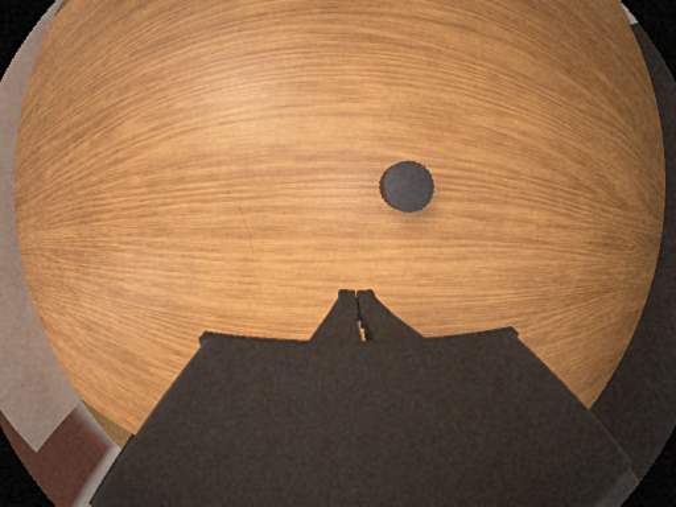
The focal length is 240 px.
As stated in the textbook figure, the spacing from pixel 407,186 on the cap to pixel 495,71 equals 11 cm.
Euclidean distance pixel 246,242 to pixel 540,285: 20.9 cm
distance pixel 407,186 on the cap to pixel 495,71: 11 cm
